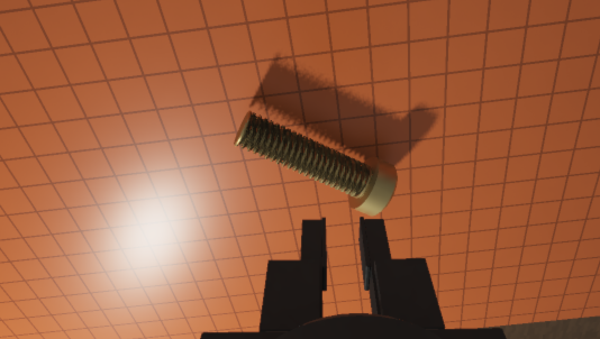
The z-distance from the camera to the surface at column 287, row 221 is 27.9 centimeters.
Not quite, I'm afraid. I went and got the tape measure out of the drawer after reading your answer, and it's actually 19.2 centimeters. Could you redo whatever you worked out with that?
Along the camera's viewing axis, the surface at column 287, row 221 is 19.2 centimeters out.
